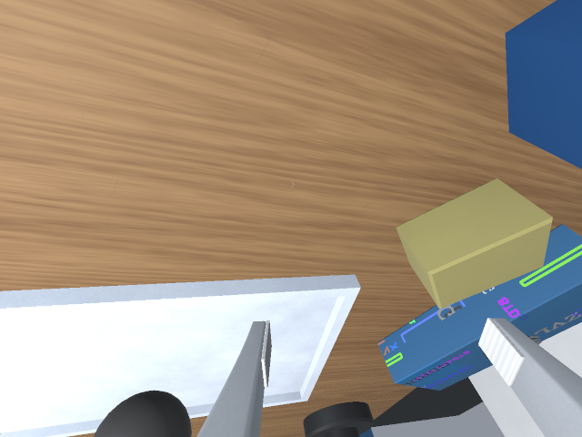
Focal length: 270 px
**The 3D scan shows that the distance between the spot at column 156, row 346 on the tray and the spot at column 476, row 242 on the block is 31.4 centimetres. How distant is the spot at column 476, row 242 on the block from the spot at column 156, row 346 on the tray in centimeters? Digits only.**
31.4

